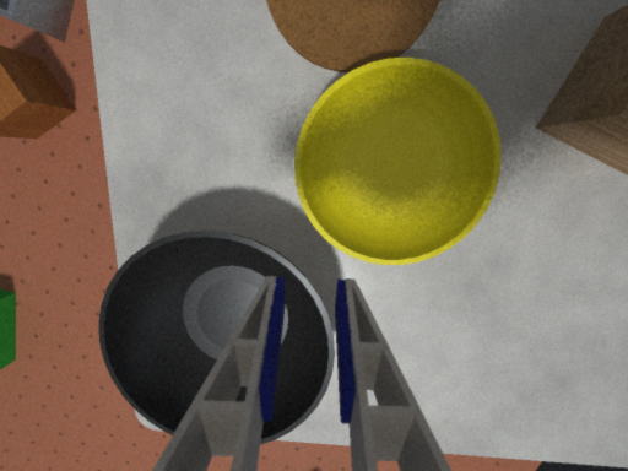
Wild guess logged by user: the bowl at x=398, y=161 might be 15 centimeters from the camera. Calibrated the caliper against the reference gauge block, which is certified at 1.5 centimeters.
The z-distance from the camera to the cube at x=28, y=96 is 16 centimeters.
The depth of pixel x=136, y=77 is 18 centimeters.
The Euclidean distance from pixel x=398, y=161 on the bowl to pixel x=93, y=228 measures 19 centimeters.
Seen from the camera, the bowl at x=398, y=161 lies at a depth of 18 centimeters.
